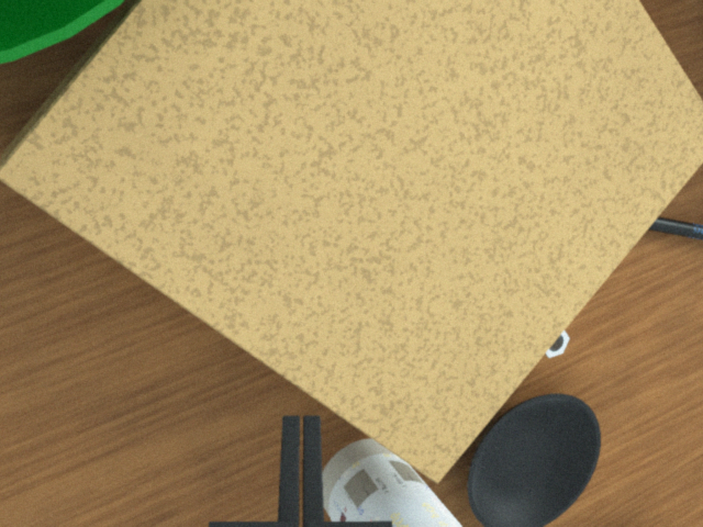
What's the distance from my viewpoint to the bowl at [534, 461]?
40.8 cm
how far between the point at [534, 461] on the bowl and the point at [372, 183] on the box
23.8 cm
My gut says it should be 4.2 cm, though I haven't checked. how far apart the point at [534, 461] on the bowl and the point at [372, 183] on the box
23.8 cm
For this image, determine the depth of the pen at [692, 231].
39.7 cm
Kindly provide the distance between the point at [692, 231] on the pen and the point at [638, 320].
6 cm
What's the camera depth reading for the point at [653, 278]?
40.8 cm
